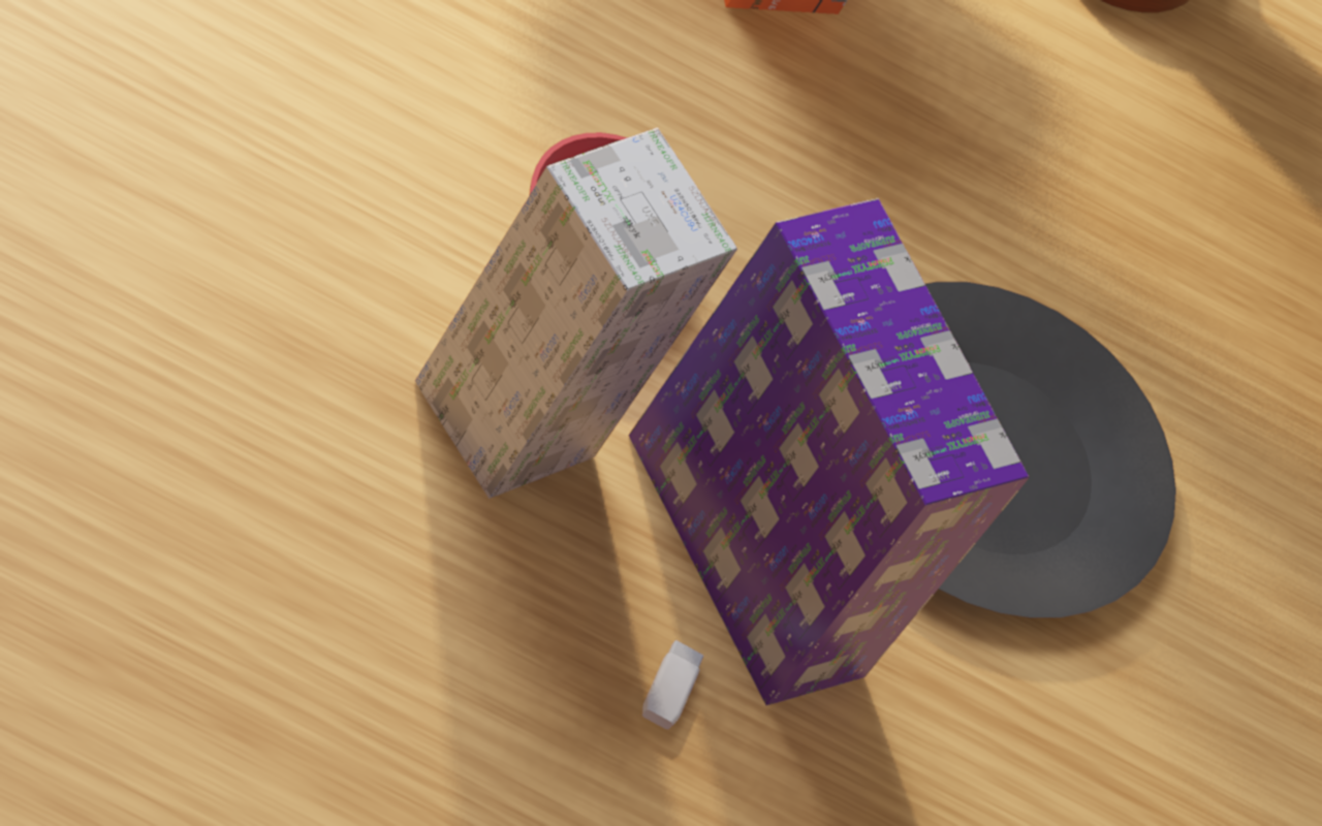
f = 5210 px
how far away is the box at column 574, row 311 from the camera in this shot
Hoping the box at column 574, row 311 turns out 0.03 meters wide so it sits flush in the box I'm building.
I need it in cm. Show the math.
True span: about 10.5 cm
Opposite edges: (491, 257), (654, 369)
Apparent span = sqrt((654 - 491)^2 + (369 - 257)^2) = 198 px
Distance = focal length * true span / apparent span = 5210 * 10.5 / 198 = 276.3 cm
